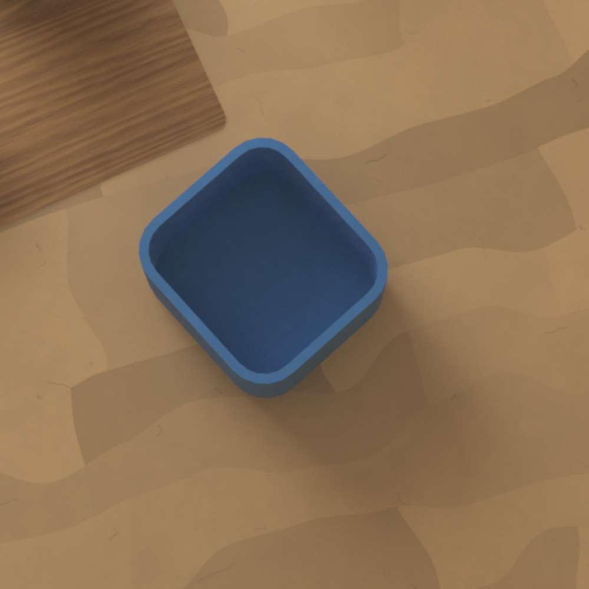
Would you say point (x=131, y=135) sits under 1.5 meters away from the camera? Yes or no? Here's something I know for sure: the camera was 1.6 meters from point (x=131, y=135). No.
